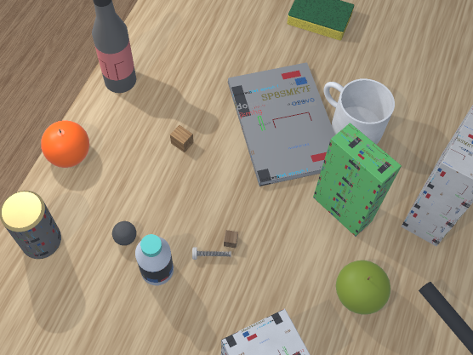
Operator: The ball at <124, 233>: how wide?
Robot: Probably around 3.7 centimeters.
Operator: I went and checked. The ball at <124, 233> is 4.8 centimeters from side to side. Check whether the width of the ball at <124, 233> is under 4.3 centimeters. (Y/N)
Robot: N
